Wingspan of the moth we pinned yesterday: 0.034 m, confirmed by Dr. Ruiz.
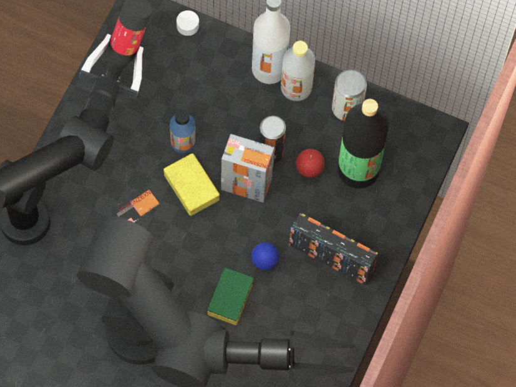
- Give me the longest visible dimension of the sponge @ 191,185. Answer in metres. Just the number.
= 0.12
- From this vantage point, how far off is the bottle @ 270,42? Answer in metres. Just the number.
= 3.79
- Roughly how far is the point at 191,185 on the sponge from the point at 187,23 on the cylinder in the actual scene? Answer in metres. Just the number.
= 0.38
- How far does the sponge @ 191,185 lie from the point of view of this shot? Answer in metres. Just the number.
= 3.82
